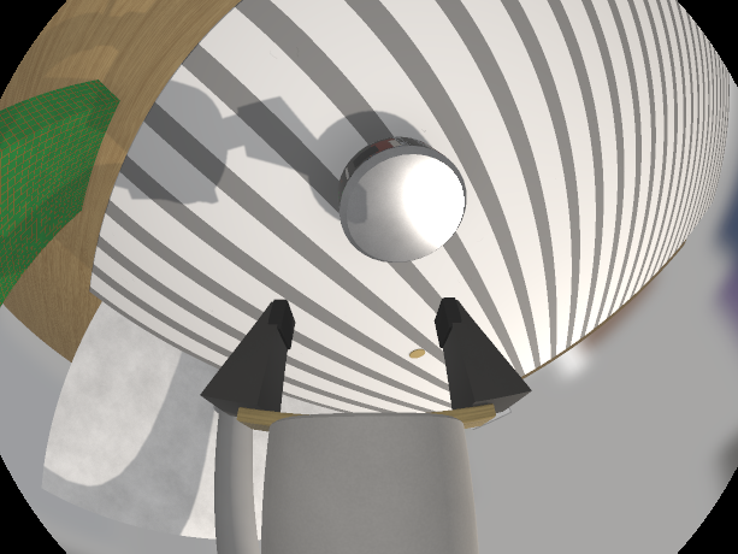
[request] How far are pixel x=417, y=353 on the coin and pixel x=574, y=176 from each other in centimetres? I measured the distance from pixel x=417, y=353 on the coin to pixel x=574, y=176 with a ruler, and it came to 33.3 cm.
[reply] 33.3 cm
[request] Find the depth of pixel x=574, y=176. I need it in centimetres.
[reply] ~20.9 cm
